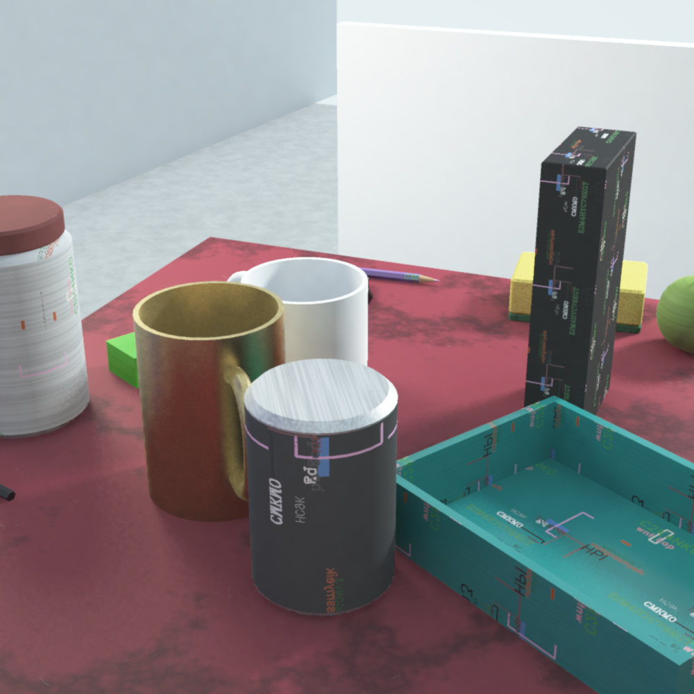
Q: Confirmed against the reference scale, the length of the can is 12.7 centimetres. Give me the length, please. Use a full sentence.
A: The longest visible dimension of the can is 12.7 centimetres.
